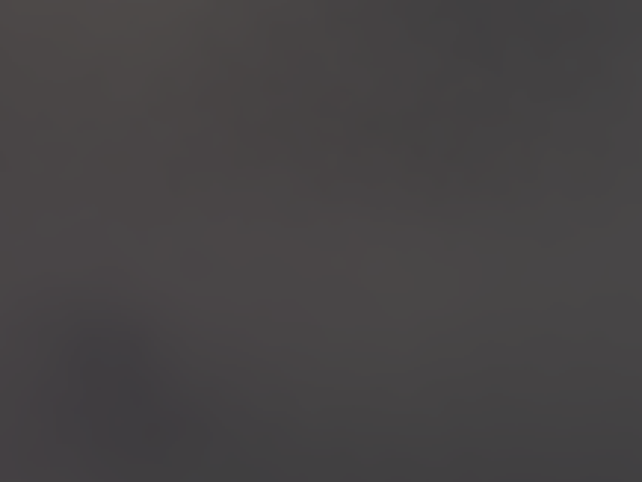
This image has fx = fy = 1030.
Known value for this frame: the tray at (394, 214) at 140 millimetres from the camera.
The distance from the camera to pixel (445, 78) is 131 millimetres.
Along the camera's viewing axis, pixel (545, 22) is 127 millimetres out.
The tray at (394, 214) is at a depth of 140 millimetres.
